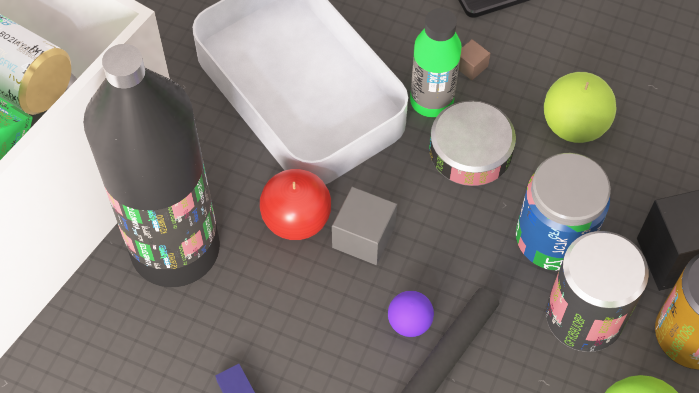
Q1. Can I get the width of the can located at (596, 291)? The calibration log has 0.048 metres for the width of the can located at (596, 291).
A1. 0.048 metres wide.

